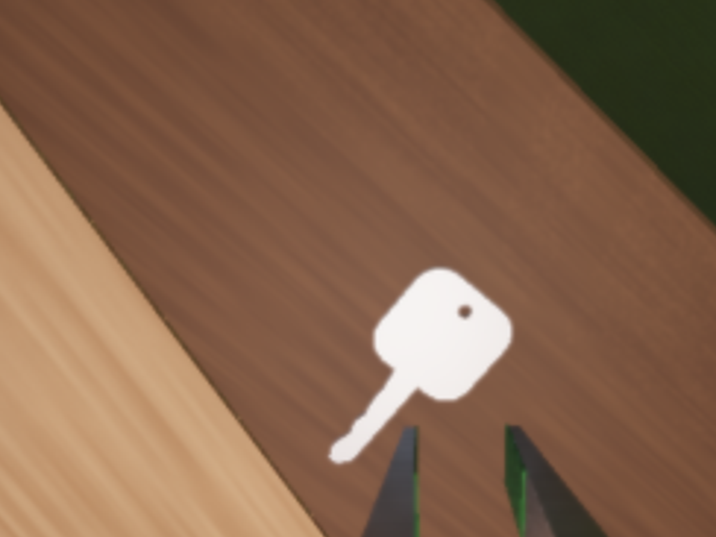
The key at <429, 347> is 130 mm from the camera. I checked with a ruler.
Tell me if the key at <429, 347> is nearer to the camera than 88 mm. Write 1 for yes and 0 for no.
0
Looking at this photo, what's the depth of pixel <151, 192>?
135 mm
